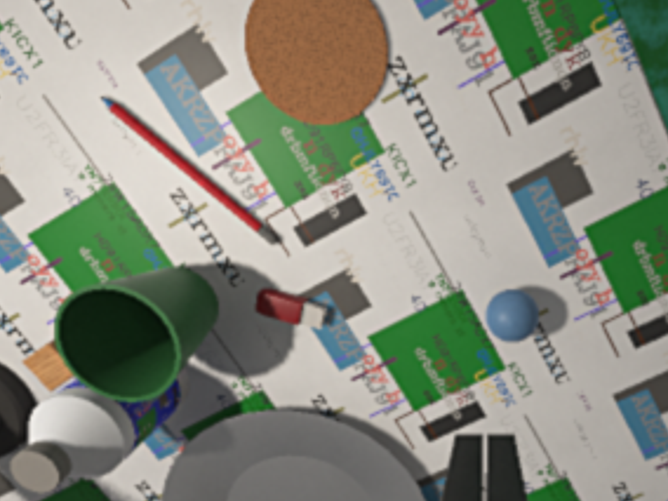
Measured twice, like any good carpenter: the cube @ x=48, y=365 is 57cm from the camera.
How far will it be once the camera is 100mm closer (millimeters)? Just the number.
470

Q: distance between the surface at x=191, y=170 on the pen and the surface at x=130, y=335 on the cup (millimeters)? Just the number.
132

